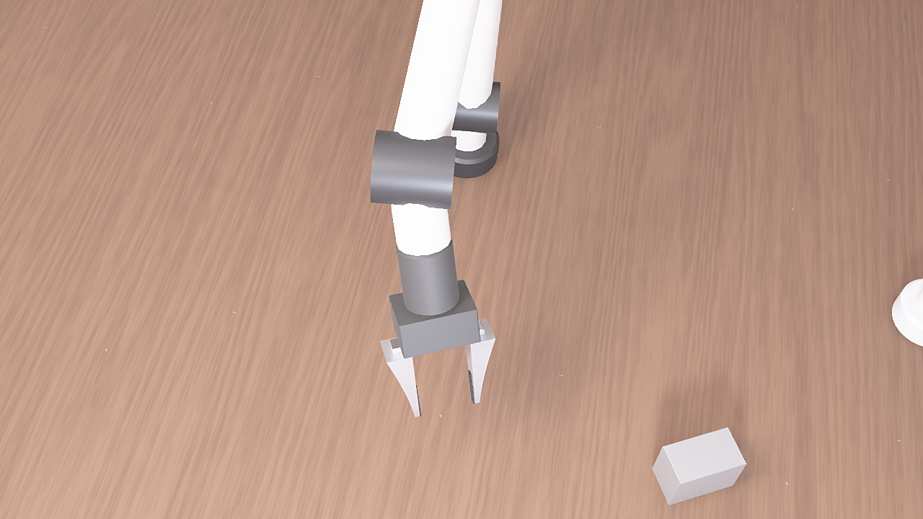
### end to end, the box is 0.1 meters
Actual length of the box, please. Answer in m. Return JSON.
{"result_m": 0.1}

